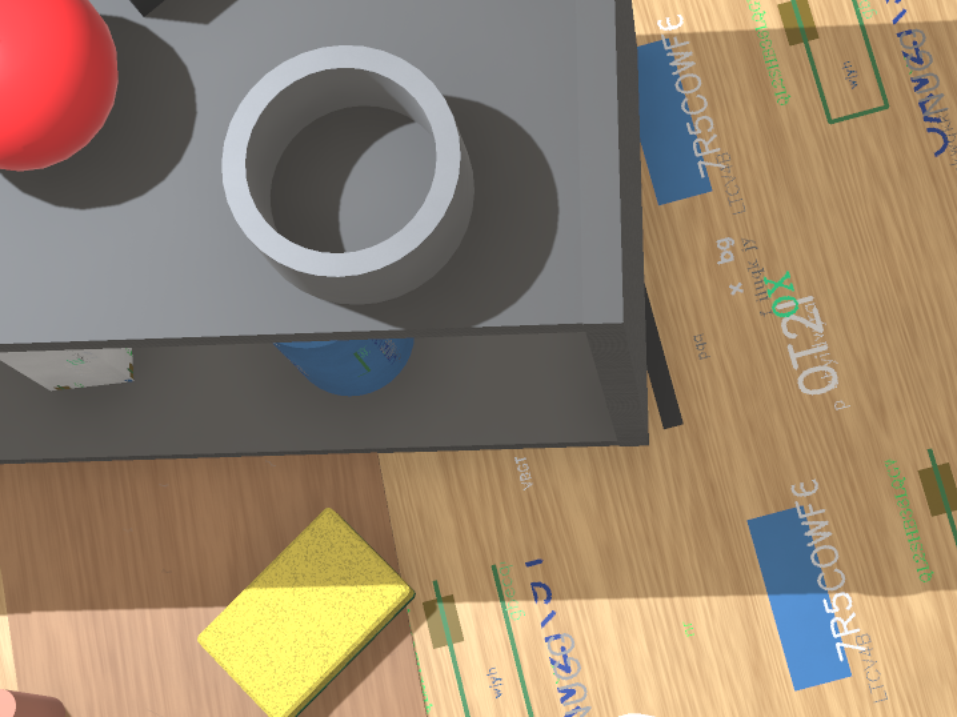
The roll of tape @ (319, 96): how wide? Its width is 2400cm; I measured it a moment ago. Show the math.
2400cm can't be right, so I'll go by the picture.
Distance ≈ 84.0 cm
Edges: (242, 228), (455, 122)
Span in pixels = √((455 - 242)² + (228 - 122)²) = 238 px
Focal length ≈ 2150 px
Real span = distance × span in pixels / focal length = 84.0 × 238 / 2150 = 9.3 cm
